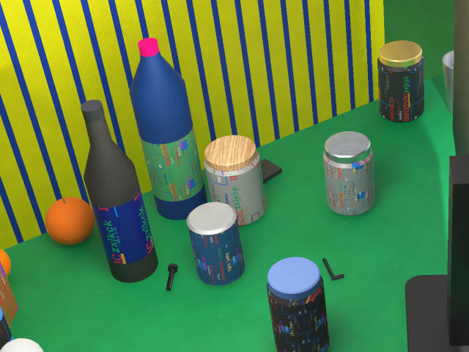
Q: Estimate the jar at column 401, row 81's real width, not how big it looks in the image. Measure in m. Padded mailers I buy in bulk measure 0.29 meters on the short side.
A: approximately 0.08 meters
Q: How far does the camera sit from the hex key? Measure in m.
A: approximately 1.3 meters
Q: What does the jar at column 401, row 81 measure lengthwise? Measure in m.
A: approximately 0.15 meters
